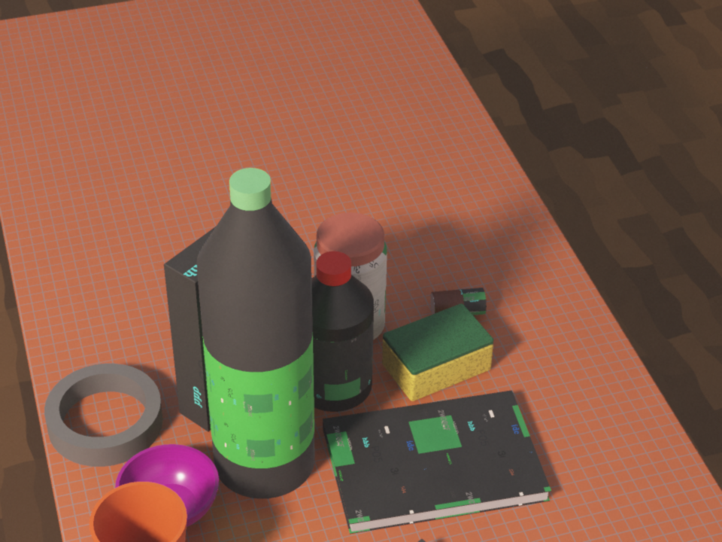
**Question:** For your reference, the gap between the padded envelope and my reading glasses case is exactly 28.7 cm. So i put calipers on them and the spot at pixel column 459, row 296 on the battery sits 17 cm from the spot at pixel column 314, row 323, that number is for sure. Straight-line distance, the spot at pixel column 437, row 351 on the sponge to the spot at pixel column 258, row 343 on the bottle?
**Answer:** 21.5 cm.

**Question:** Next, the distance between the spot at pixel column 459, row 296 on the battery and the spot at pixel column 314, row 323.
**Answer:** 17 cm.

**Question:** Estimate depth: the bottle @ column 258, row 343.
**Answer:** 97.3 cm.

